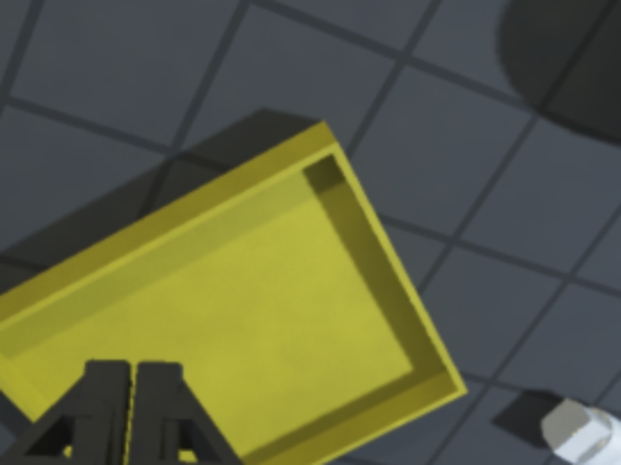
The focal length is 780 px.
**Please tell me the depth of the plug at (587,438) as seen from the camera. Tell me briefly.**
It's 32.2 centimeters away.

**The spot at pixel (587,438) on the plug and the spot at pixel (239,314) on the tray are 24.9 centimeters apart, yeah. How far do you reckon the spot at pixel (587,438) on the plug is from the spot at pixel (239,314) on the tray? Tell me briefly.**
Using the given value, 24.9 centimeters.

